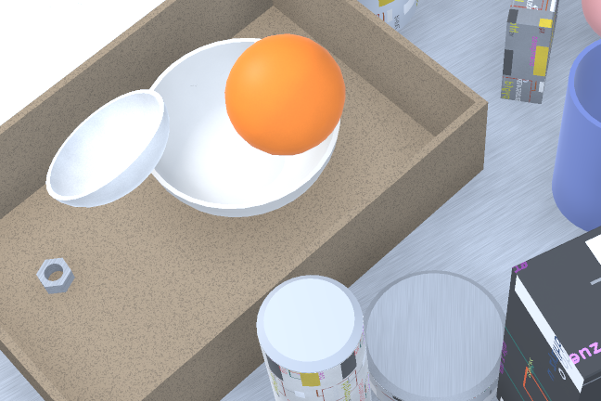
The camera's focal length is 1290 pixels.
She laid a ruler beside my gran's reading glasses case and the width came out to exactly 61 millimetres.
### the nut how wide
Roughly 19 millimetres

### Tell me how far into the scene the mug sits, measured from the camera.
Roughly 711 millimetres

